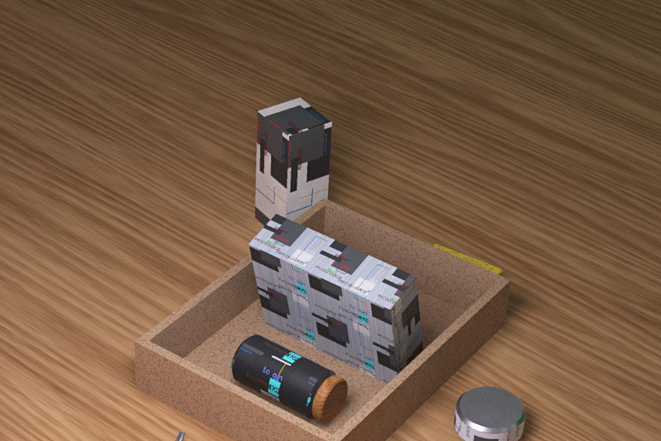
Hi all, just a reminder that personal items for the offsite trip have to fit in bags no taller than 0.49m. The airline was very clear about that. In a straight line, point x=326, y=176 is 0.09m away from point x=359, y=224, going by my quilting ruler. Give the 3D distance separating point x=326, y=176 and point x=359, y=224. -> 0.09m.
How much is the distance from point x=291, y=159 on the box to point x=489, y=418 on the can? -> Around 0.46m.
